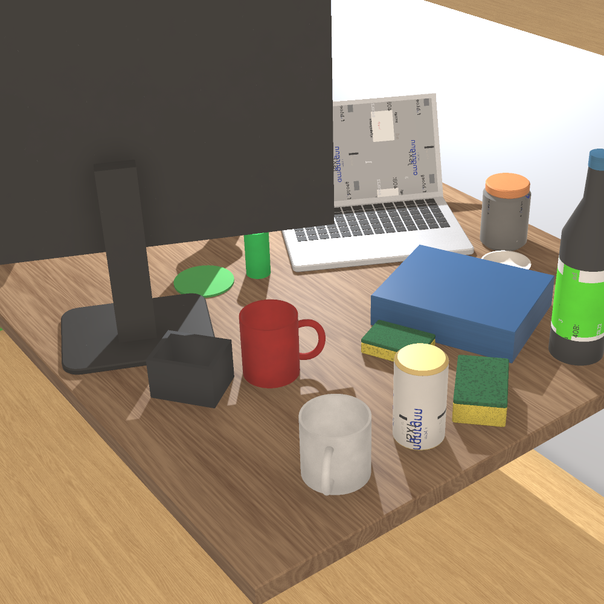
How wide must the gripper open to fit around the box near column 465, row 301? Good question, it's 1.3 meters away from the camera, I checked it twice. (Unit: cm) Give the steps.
Distance from the camera = 130.0 cm, as given
Opposite edges: (386, 279), (539, 321)
Size in the image = √((539 − 386)² + (321 − 279)²) = 159 px
Focal length ≈ 1040 px
Actual size = distance from the camera × size in the image ÷ focal length = 130.0 × 159 ÷ 1040 = 19.9 cm
